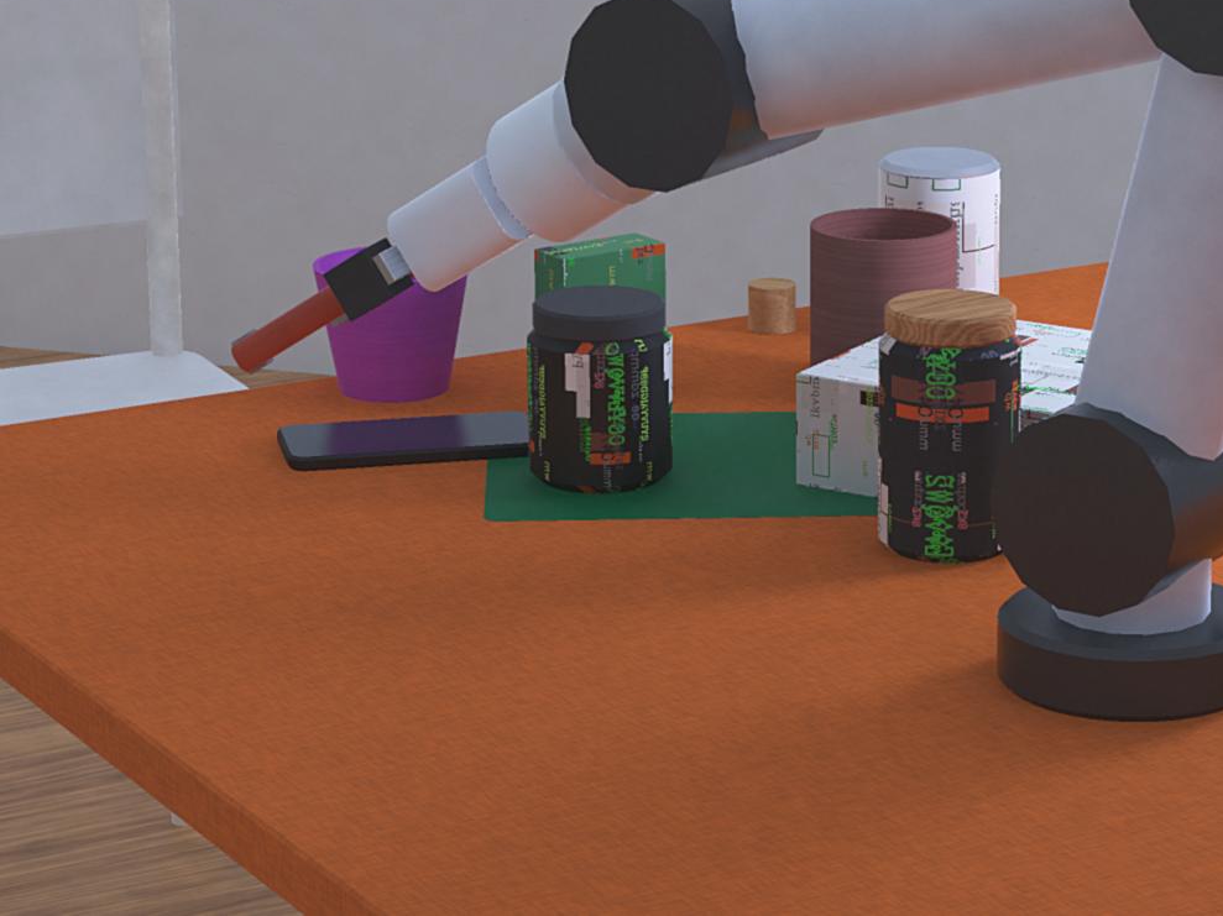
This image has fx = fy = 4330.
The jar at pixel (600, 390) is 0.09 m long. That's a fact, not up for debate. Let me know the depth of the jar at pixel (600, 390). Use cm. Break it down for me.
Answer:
Actual size ≈ 9.0 cm, as given
Edge pixels: (599, 286), (599, 492)
Size in pixels = 492 - 286 = 206 px
Depth = focal length × actual size / size in pixels = 4330 × 9.0 / 206 = 189.2 cm
